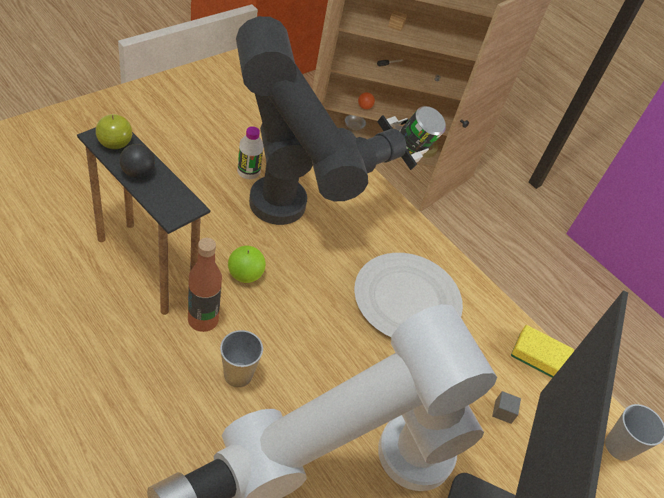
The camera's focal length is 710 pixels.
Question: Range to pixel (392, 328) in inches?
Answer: Estimated at 57 in.

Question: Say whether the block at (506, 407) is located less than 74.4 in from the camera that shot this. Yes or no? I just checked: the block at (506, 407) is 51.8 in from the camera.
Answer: yes

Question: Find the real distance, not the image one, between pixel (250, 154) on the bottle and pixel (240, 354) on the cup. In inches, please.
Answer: Straight line: 19.2 in.

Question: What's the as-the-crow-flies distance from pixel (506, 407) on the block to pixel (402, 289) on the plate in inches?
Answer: It comes to 12.9 in.

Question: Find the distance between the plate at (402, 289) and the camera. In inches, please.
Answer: Depth: 58.9 in.

